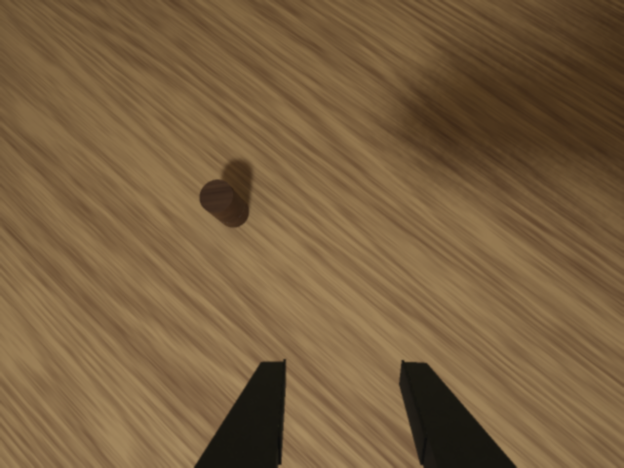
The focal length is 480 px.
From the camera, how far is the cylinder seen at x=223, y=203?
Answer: 0.302 metres
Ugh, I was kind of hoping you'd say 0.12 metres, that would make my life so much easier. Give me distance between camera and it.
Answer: 0.302 metres
